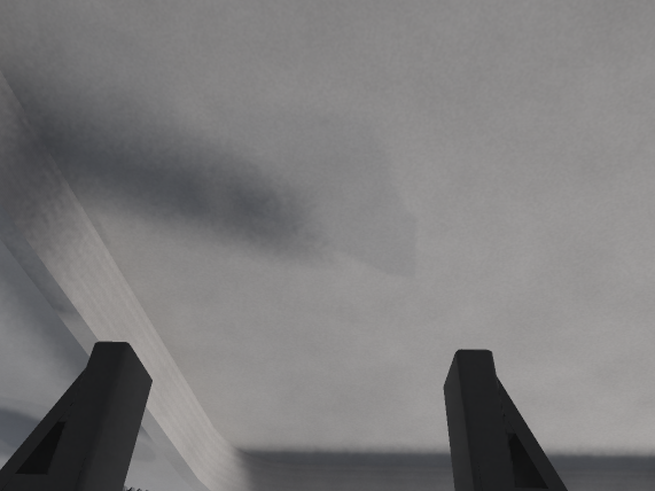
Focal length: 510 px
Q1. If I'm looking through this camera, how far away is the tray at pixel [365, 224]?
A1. around 0.131 m

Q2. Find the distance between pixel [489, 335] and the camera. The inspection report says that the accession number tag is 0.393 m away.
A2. around 0.152 m

